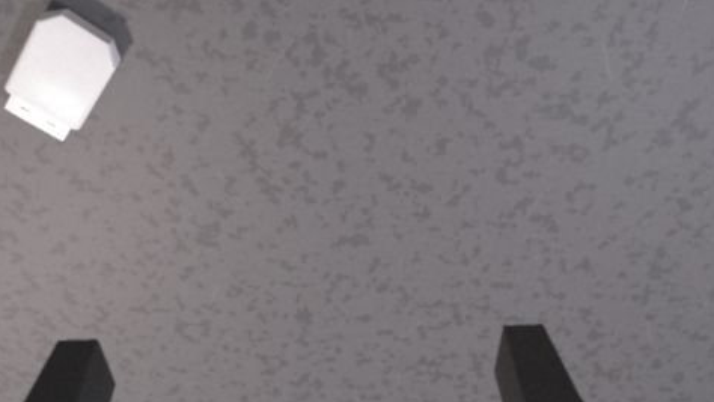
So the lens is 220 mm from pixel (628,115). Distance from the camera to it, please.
The answer is 220 mm.
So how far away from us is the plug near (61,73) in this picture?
Depth: 201 mm.
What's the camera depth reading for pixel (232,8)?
The depth is 198 mm.
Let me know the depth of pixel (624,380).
The depth is 303 mm.
